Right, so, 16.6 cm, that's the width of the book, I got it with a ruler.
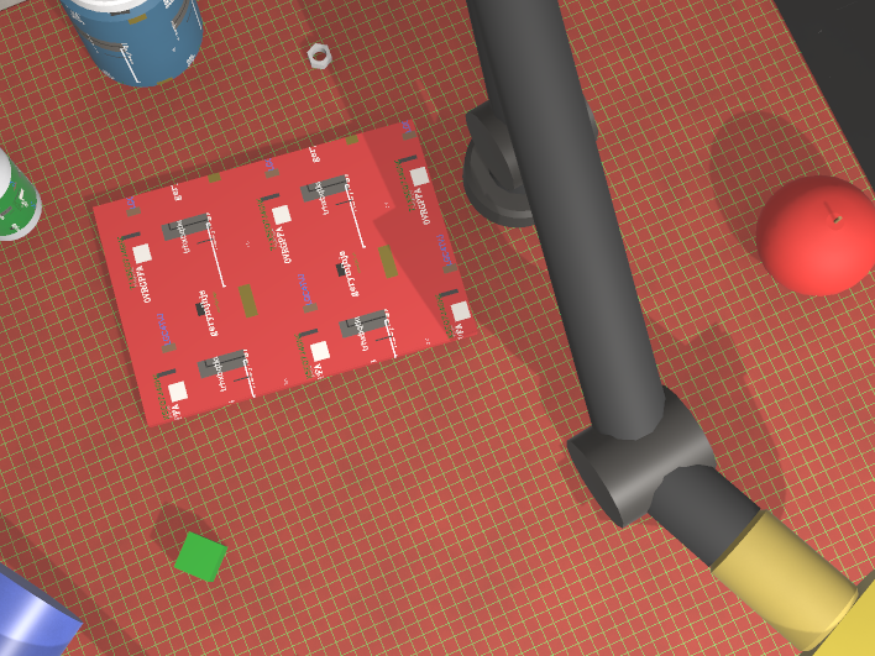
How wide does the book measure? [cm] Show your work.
Real size = 16.6 cm (given)
Answer: 16.6 cm
